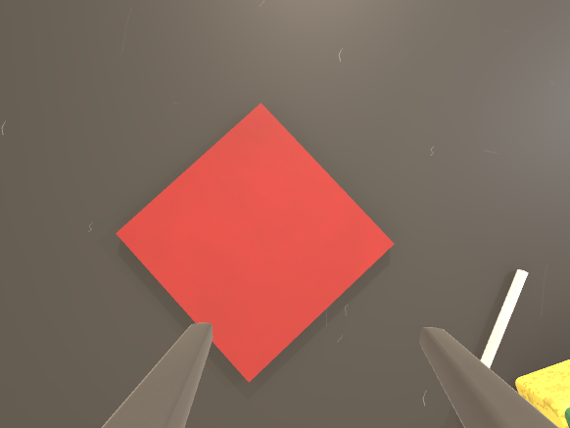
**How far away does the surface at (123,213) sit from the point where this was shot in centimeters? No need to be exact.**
17cm

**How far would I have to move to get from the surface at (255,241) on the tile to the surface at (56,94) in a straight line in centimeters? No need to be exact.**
13cm

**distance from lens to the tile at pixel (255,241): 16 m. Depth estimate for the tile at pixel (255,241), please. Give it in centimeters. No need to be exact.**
It looks closer to 16cm, so I'd double-check that 16 m.

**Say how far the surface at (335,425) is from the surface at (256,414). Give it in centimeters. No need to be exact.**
4cm

